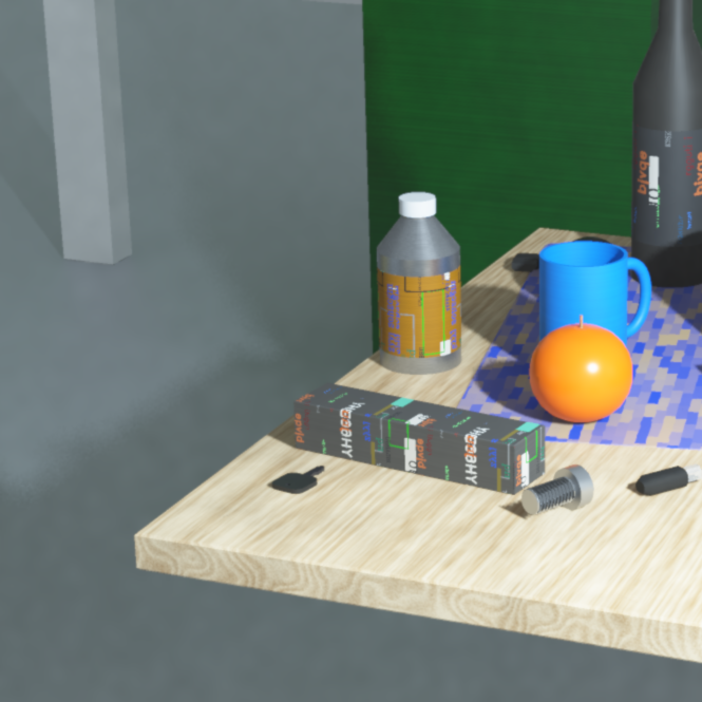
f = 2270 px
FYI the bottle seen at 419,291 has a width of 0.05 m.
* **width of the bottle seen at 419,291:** 0.05 m
